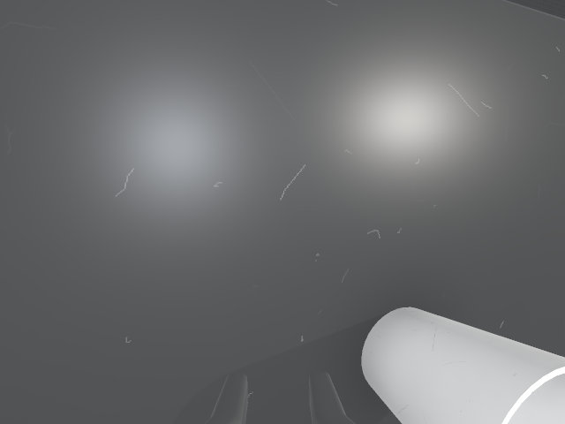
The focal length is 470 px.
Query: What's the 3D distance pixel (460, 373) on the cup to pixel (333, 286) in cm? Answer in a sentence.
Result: The direct distance between pixel (460, 373) on the cup and pixel (333, 286) works out to 8.4 centimetres.
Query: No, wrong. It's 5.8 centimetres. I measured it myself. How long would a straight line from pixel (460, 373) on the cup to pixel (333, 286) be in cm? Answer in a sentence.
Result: Between pixel (460, 373) on the cup and pixel (333, 286), the distance is 5.8 centimetres.
